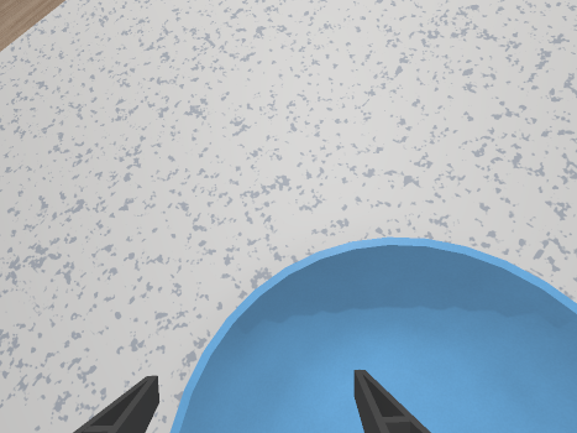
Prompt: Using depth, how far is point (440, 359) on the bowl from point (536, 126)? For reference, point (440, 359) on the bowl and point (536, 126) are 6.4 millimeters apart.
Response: It looks closer to 129 millimeters, so I'd double-check that 6.4 millimeters.

